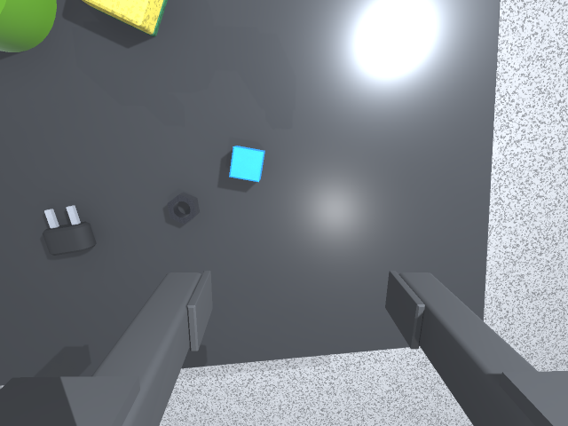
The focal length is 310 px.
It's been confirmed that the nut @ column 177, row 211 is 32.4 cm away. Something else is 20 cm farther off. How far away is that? Going by the figure you gave, it's 52.4 cm.
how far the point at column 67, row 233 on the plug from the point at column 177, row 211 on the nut It comes to 10.9 cm.
